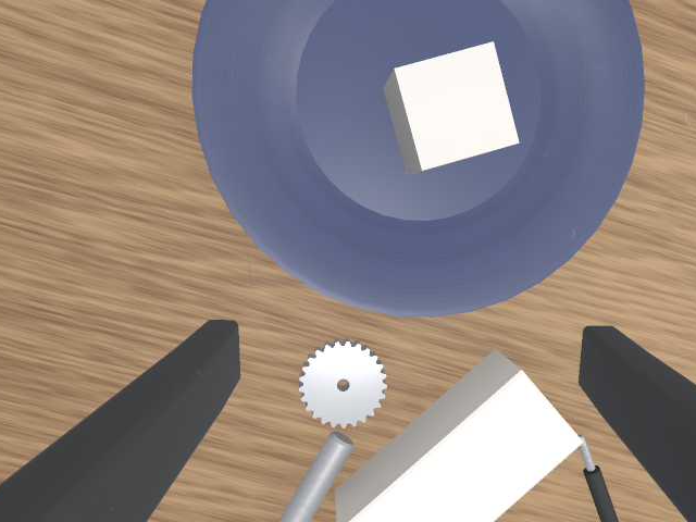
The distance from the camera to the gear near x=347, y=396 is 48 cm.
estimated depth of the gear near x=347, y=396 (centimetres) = 48
